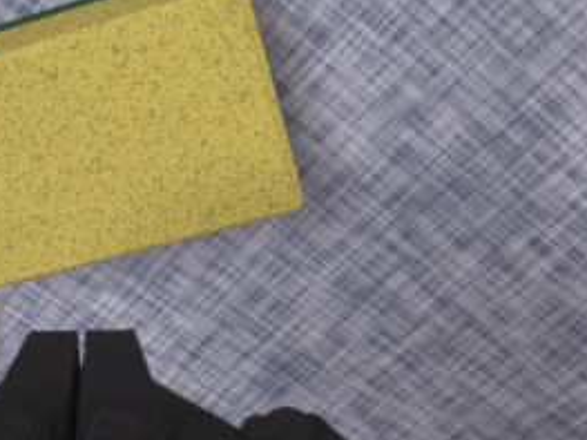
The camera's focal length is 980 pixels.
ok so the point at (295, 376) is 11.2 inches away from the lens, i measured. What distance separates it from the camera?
11.2 inches.
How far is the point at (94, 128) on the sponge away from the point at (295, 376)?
4.2 inches.
